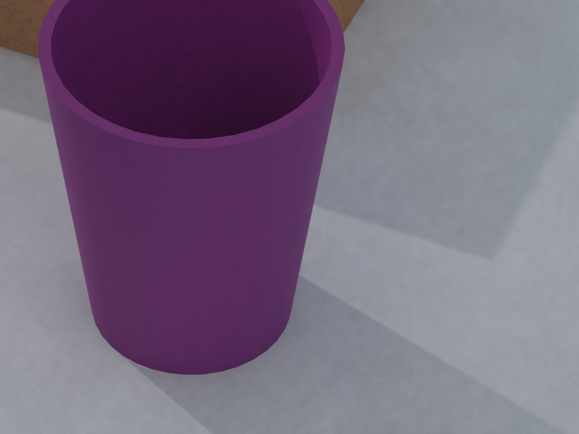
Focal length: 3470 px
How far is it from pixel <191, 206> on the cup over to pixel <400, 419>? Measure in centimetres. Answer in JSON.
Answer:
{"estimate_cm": 8.3}
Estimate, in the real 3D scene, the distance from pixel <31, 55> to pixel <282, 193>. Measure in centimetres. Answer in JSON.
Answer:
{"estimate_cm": 14.7}
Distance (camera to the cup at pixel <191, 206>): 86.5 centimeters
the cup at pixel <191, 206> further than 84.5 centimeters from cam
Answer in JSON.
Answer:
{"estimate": true}
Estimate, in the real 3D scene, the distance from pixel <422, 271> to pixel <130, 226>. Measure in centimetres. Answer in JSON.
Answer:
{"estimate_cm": 10.7}
